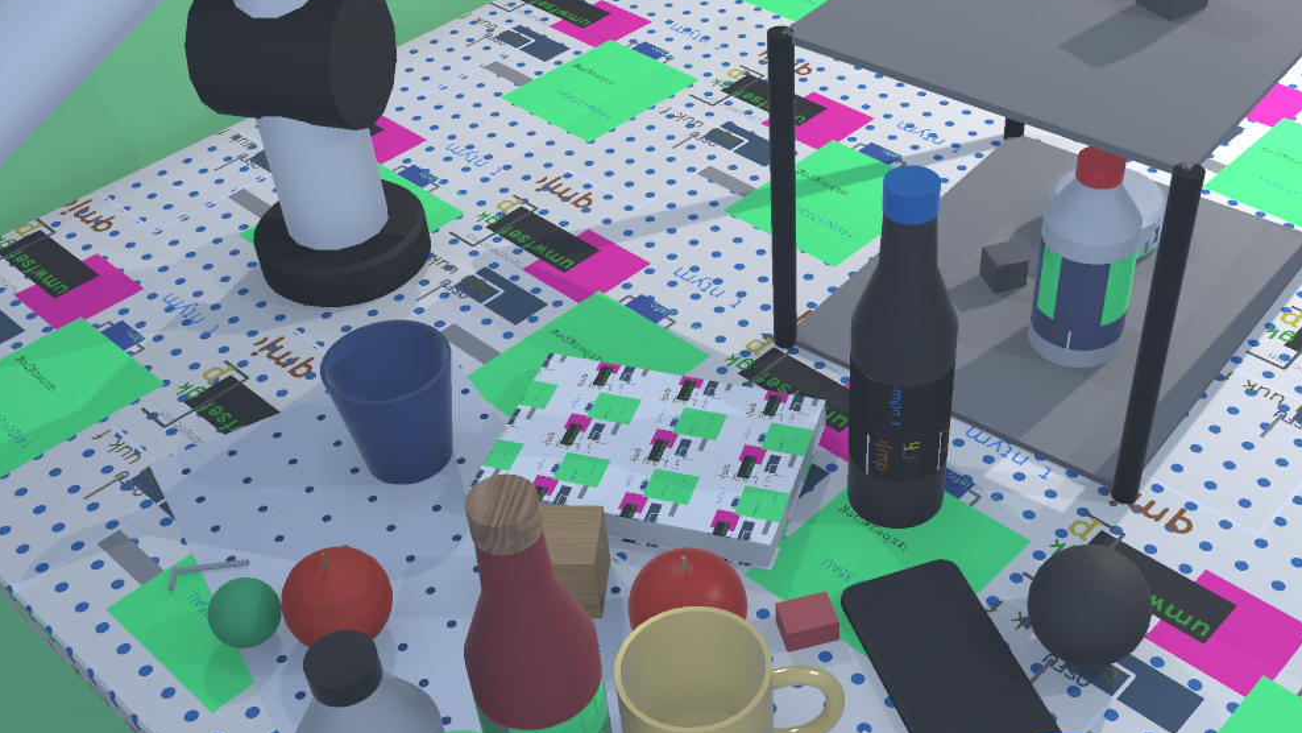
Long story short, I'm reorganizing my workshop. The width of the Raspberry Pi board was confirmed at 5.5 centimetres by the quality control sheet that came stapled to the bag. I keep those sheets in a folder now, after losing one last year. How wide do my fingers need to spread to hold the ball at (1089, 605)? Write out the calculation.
Distance from the camera ~ 79.6 cm
Edge pixels: (1027, 605), (1151, 605)
Size in the image = 1151 - 1027 = 124 px
Focal length ~ 1490 px
True size = distance from the camera * size in the image / focal length = 79.6 * 124 / 1490 = 6.6 cm
